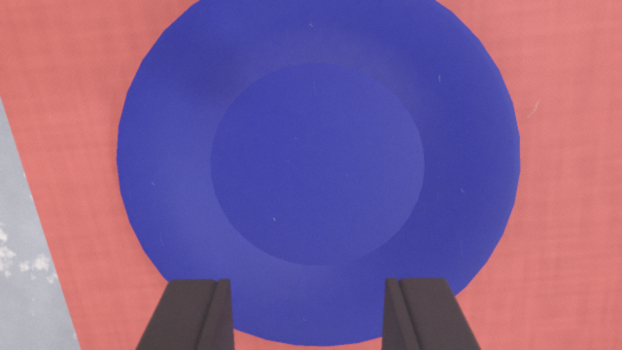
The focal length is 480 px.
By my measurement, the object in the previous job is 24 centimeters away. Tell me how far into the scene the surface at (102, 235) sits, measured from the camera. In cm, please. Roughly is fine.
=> Roughly 24 centimeters.
